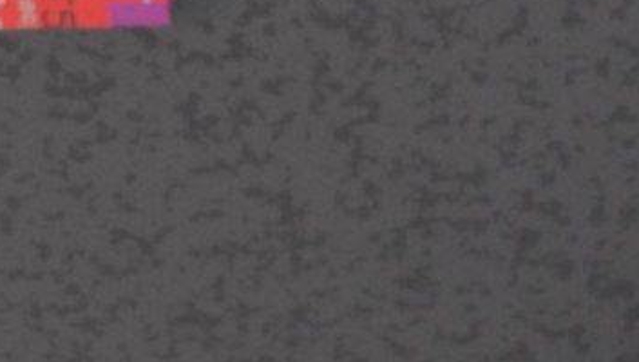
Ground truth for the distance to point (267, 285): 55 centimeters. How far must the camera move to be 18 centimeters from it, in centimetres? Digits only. 37
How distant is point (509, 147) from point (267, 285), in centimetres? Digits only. 11.8
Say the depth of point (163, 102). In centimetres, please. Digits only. 48.7
